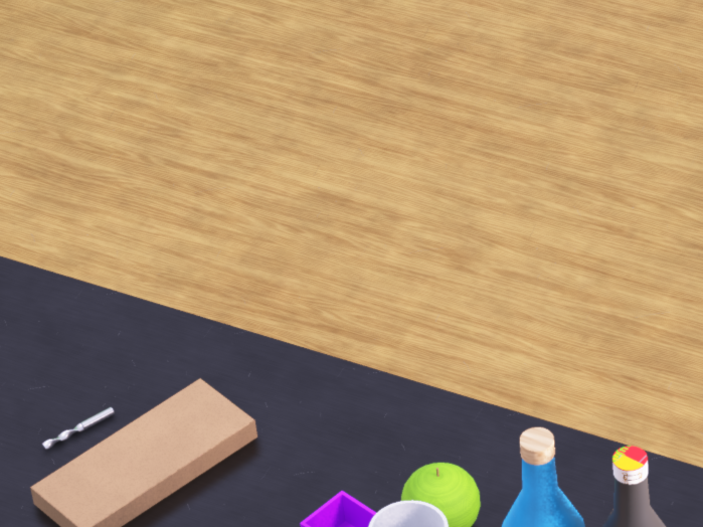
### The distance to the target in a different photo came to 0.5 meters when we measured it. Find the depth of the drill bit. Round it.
3.4 meters

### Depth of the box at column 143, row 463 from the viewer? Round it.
3.3 meters

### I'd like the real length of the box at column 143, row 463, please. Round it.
0.2 meters

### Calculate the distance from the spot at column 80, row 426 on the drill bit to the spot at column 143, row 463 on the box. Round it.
0.1 meters

